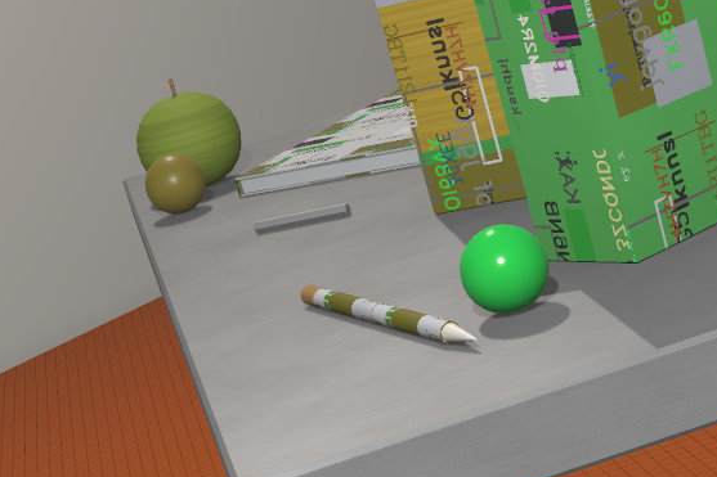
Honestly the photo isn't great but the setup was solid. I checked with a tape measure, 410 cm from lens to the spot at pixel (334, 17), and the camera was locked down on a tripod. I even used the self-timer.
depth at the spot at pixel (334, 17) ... 410 cm
